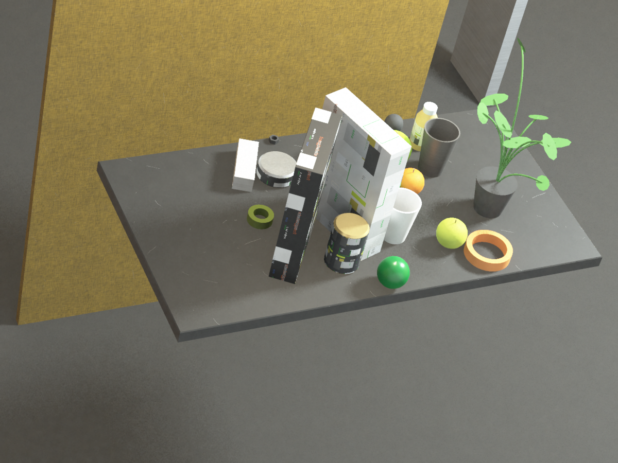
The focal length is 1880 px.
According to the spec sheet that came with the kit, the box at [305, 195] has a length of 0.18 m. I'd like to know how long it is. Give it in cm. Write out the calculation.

Physical size = 18.0 cm (your figure)
There's nothing to calculate: the length is 18.0 cm.
